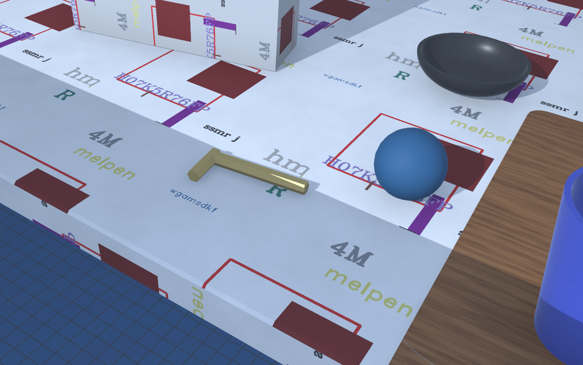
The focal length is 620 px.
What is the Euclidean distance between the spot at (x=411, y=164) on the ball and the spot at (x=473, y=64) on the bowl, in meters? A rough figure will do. Roughly 0.22 metres
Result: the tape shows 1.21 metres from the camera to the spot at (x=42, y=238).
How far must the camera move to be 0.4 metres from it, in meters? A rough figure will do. 0.81 metres
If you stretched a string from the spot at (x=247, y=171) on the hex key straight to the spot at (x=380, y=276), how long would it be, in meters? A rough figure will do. Roughly 0.12 metres
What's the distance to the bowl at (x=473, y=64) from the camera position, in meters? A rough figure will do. Roughly 0.55 metres
